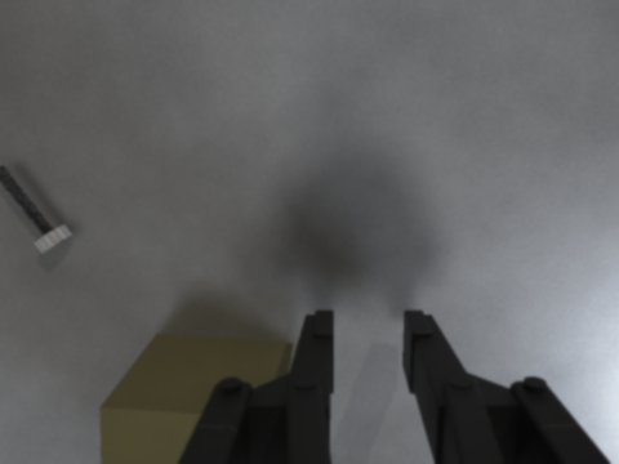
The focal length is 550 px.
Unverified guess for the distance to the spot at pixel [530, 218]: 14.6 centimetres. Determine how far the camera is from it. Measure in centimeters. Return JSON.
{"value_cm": 16.3}
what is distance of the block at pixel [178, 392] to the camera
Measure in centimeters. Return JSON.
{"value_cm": 14.4}
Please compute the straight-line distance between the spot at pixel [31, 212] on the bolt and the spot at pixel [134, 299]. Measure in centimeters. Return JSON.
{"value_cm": 3.9}
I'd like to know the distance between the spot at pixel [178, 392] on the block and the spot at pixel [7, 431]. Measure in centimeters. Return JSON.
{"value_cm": 8.3}
